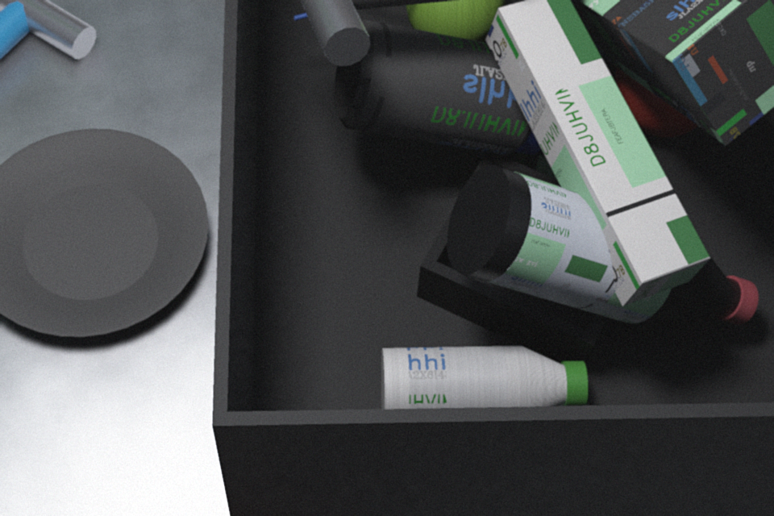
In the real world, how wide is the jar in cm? The width across the jar works out to 6.9 cm.
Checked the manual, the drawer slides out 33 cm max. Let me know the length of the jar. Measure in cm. The span of the jar along its longest direction is 12.1 cm.
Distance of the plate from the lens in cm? The camera depth at the plate is 94 cm.
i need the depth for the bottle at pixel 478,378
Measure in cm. The distance between the lens and the bottle at pixel 478,378 is 84.3 cm.
